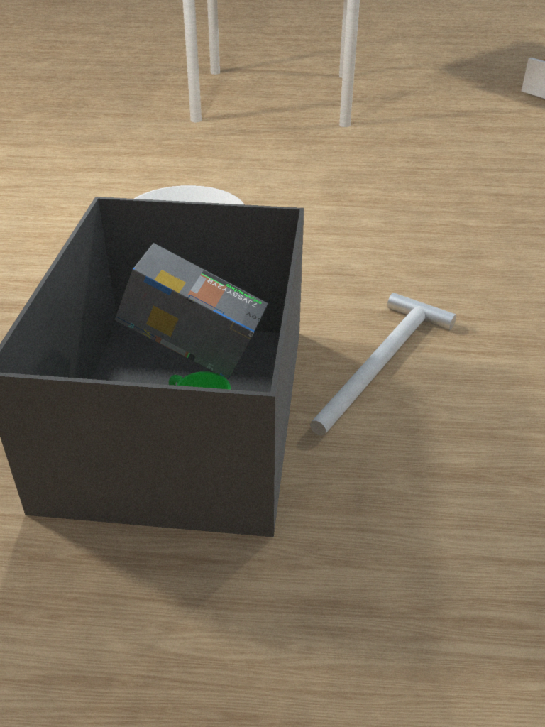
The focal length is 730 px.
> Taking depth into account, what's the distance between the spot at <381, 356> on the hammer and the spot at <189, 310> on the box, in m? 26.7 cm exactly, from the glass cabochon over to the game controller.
0.325
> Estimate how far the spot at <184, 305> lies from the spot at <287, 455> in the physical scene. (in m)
0.238
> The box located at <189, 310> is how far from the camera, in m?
0.896
